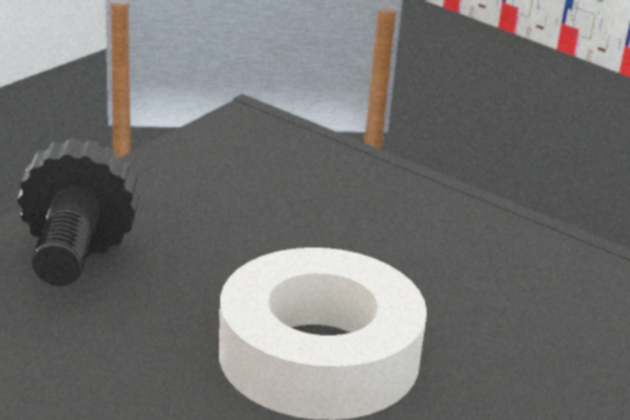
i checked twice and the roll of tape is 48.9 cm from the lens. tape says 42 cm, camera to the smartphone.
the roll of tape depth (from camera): 48.9 cm
